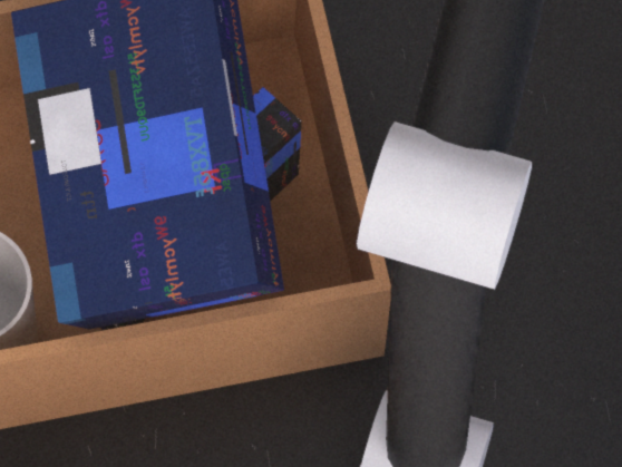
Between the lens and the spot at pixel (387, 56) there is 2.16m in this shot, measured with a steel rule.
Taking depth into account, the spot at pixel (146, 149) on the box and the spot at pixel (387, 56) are 0.23m apart.
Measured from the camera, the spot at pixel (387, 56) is 2.16m away.
